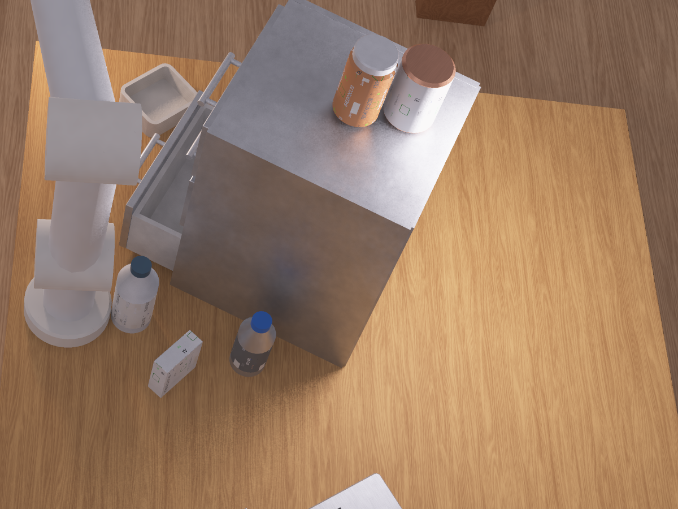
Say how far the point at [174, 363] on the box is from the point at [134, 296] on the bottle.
About 0.12 meters.

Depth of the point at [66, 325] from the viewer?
About 2.08 meters.

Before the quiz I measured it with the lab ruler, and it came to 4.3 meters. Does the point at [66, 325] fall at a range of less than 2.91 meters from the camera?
No.

